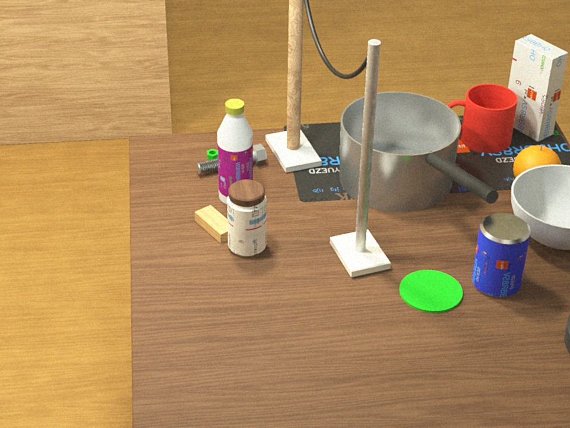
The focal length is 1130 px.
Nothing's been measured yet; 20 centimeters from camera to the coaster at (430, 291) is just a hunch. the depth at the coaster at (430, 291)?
171 centimeters.
